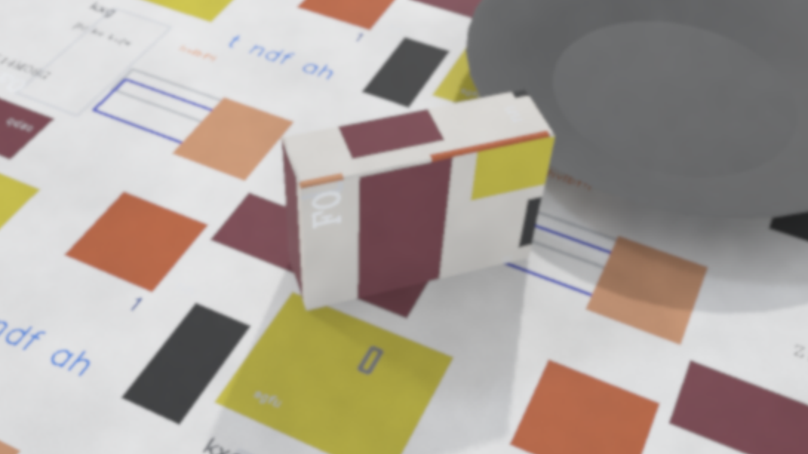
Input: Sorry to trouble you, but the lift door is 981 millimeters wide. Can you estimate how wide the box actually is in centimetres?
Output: Roughly 9.1cm
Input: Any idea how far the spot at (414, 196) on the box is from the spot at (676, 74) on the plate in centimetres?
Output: Roughly 18cm
